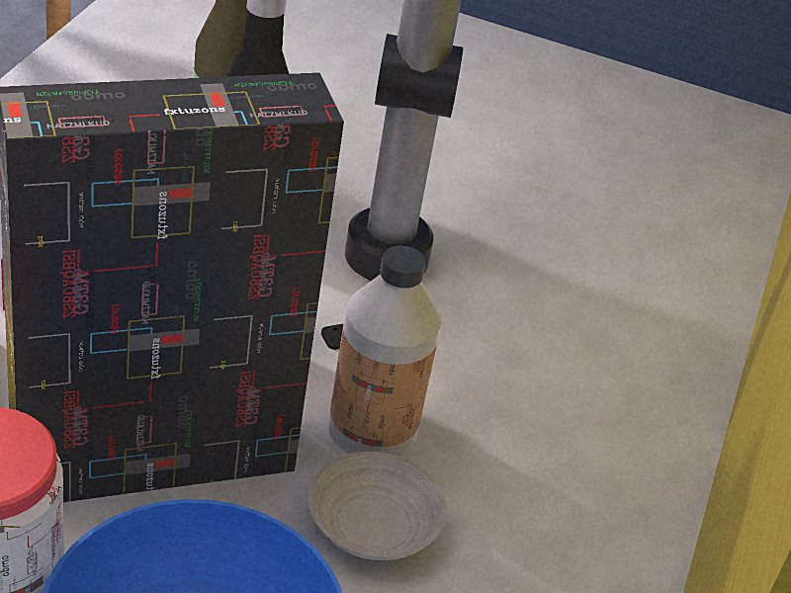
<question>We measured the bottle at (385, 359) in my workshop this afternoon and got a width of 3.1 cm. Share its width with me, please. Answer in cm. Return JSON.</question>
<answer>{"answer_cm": 3.1}</answer>
